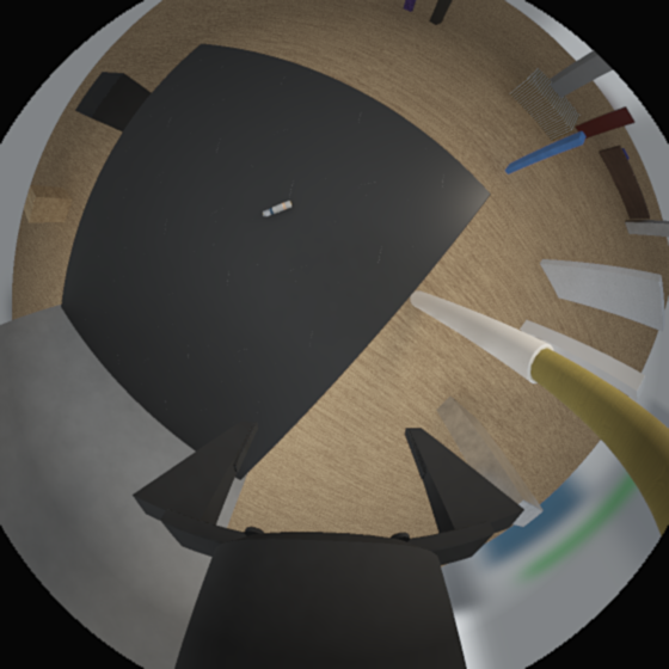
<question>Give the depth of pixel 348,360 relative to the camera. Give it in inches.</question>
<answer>15.3 in</answer>
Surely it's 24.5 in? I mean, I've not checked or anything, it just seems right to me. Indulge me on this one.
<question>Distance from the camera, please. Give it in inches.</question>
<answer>15.3 in</answer>
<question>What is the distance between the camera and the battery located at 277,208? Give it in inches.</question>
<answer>12.3 in</answer>
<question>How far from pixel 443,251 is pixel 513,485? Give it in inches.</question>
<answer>39.3 in</answer>
